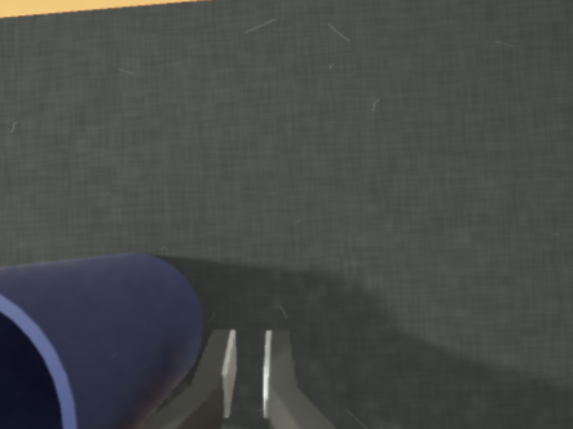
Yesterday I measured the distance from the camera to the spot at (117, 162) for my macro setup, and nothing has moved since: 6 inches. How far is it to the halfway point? 3 inches
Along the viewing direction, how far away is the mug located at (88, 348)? 3 inches
